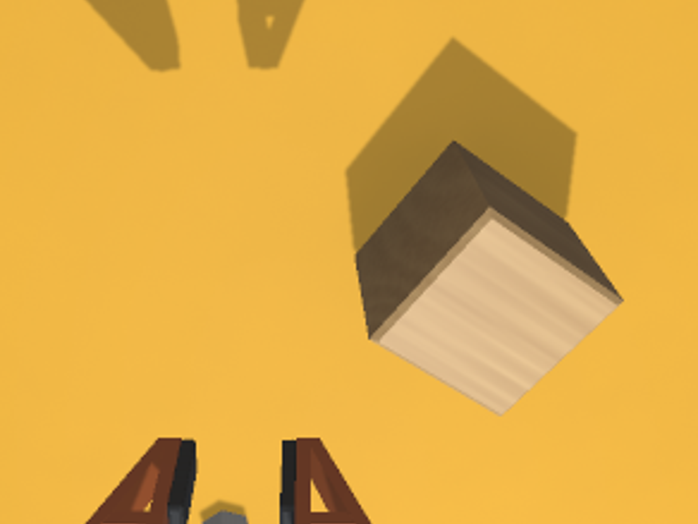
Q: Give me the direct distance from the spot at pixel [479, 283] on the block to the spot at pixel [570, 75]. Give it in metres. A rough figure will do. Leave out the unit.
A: 0.05
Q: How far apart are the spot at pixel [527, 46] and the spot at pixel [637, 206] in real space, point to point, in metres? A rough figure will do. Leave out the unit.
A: 0.05
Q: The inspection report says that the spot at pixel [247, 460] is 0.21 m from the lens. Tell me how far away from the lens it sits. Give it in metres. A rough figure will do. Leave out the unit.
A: 0.21
